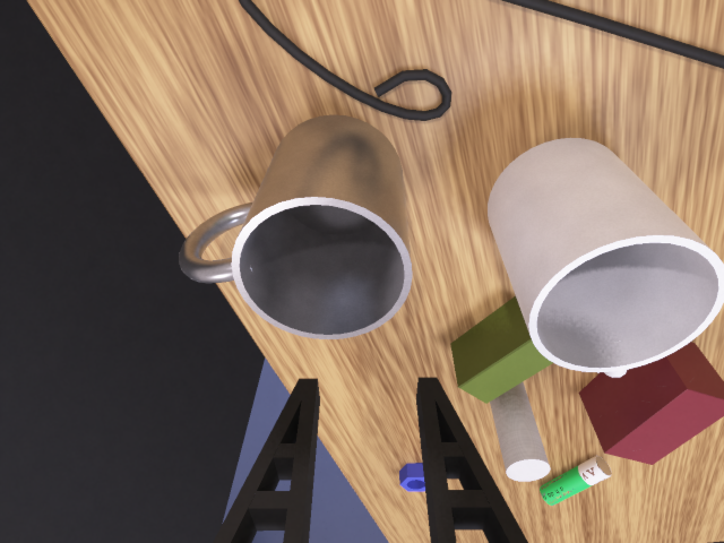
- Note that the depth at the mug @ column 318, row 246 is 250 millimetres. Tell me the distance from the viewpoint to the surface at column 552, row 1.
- The camera is 189 millimetres from the surface at column 552, row 1.
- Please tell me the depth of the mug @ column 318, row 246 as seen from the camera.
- The stated value is 250 millimetres.
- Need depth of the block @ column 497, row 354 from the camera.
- 276 millimetres.
